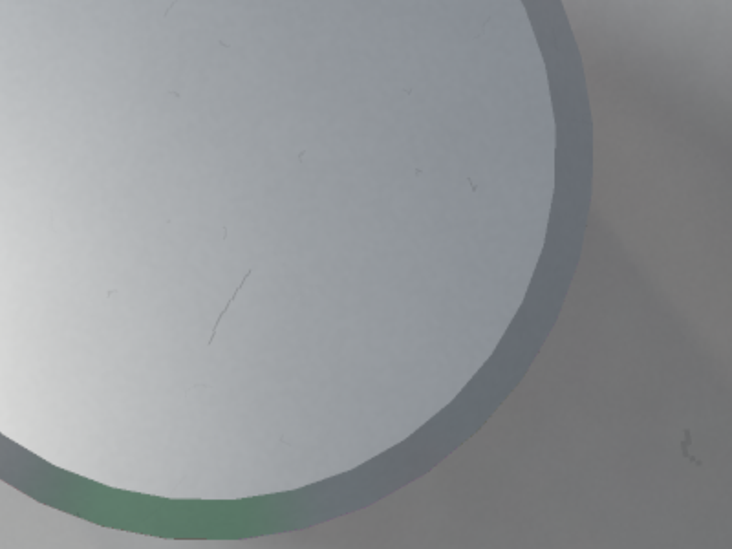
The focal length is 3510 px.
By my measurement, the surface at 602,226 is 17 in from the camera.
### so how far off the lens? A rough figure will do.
17 in.

